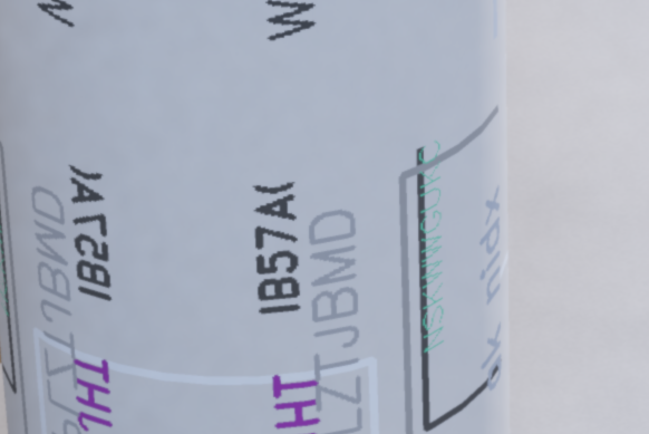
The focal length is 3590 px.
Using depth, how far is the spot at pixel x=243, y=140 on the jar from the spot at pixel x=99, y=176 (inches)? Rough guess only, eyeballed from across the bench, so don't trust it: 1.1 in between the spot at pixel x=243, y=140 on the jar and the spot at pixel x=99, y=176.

About 0.9 in

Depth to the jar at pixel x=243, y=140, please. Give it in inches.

About 19.3 in

